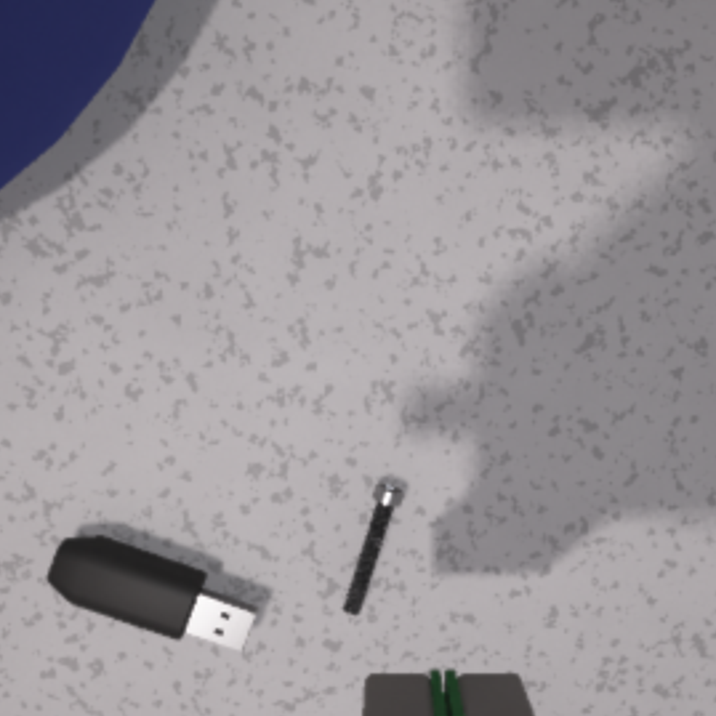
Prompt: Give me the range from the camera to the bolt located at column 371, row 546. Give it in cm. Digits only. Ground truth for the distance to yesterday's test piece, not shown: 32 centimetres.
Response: 16.3

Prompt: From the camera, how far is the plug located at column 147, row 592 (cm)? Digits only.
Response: 15.7

